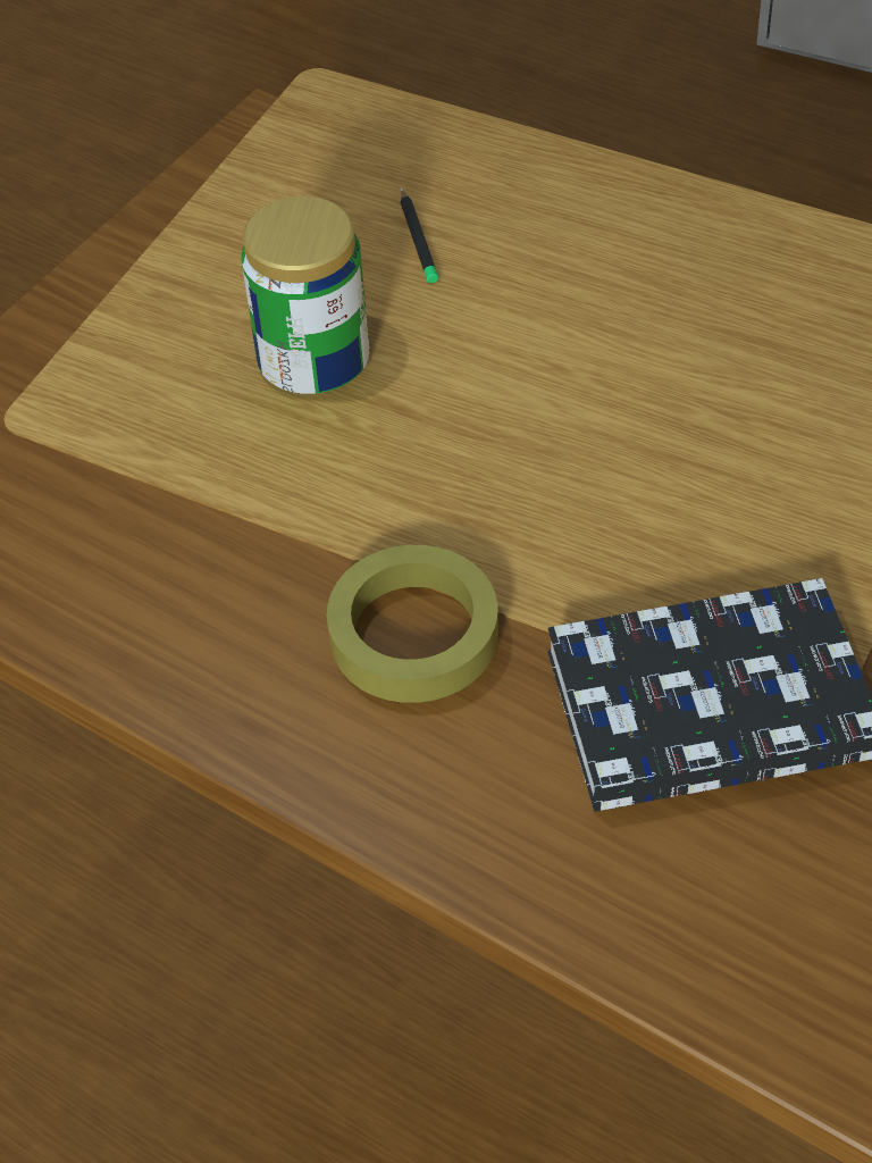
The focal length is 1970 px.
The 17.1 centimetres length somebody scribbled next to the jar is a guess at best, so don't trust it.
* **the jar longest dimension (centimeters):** 13.4
